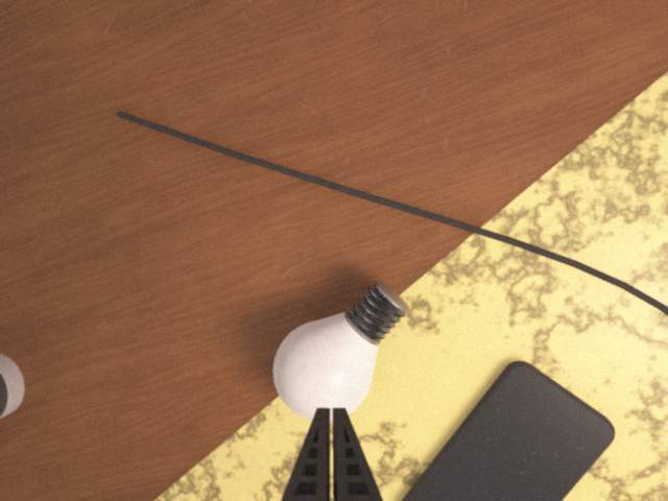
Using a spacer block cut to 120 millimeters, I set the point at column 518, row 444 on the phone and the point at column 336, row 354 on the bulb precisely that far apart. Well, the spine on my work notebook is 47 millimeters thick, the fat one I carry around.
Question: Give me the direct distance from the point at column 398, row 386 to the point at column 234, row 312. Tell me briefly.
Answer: Straight line: 110 millimeters.

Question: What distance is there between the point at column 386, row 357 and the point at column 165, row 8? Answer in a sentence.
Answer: It comes to 249 millimeters.

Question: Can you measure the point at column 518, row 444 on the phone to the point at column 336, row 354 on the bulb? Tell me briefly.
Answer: 120 millimeters

